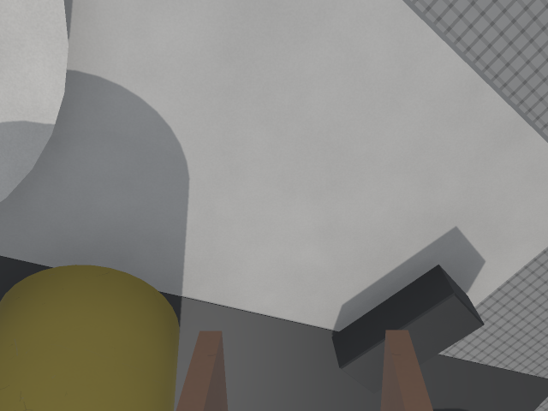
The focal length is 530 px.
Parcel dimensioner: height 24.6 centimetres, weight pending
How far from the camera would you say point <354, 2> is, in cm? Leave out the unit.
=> 19
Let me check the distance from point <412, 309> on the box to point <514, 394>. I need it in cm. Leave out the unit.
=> 13
